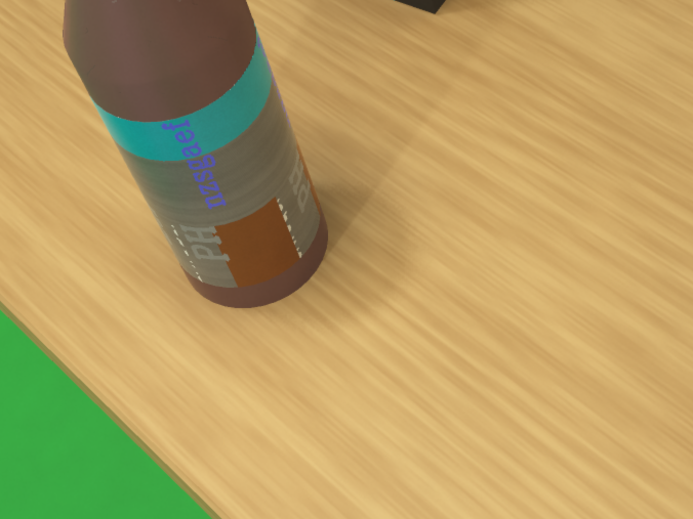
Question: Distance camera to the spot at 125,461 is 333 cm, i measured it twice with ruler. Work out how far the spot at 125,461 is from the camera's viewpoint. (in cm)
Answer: 333 cm

